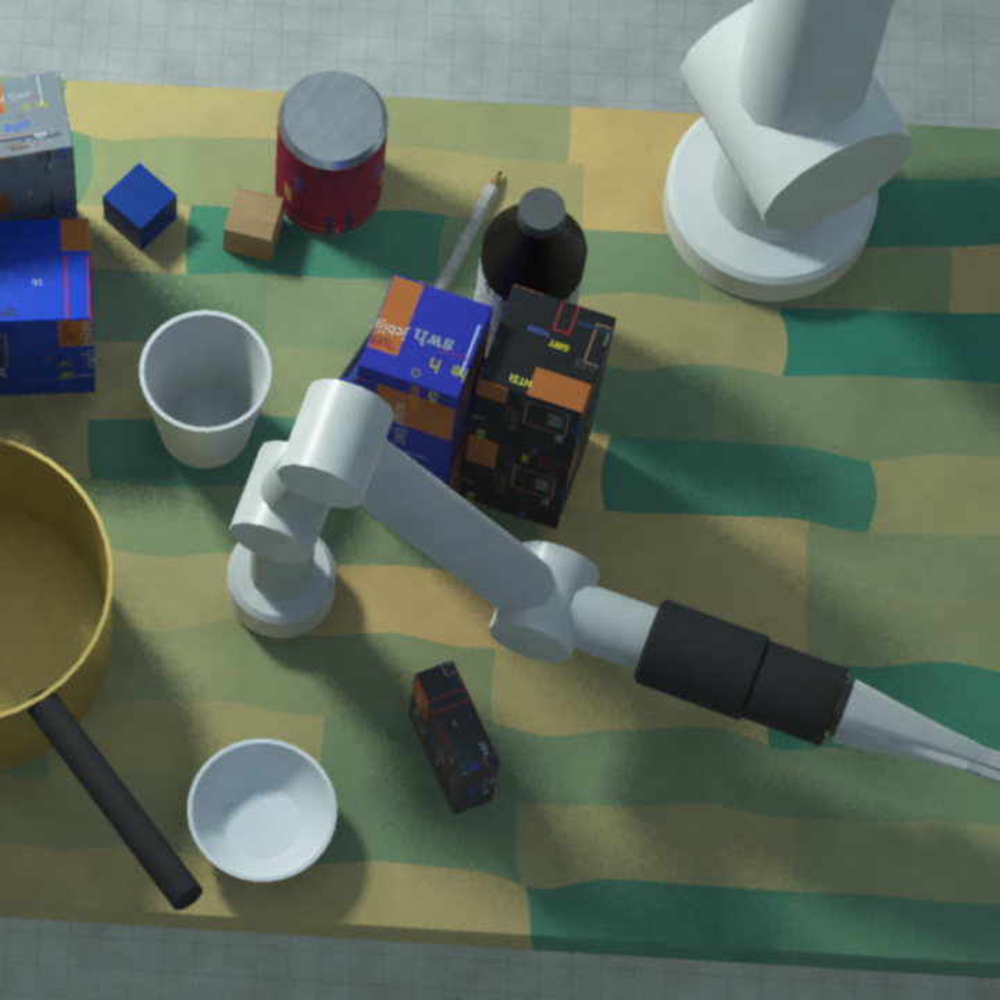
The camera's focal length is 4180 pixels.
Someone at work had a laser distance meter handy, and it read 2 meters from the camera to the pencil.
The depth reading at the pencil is 2 meters.
